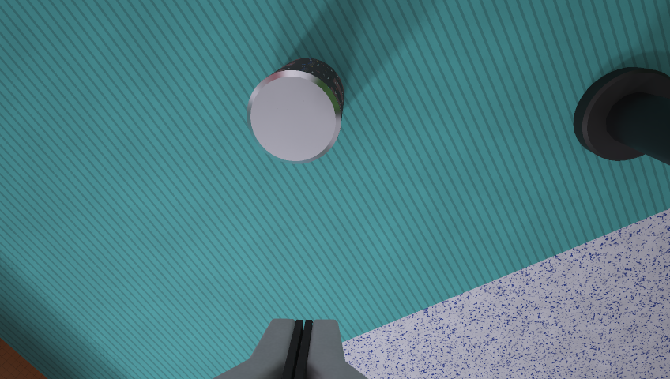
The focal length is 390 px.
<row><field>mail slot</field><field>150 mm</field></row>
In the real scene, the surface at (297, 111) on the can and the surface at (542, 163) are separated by 280 mm, point to point.
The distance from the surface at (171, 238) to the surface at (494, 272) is 397 mm.
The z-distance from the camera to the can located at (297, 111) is 297 mm.
